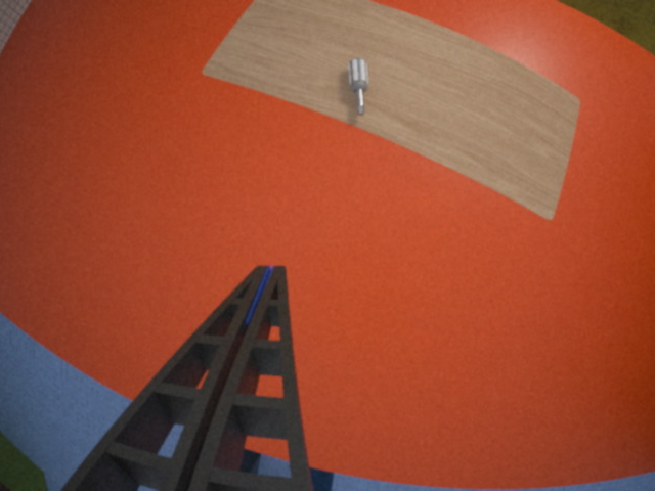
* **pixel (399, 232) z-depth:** 36.3 cm.
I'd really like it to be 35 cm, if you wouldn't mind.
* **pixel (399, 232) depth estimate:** 36.3 cm.
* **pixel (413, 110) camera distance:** 37.1 cm.
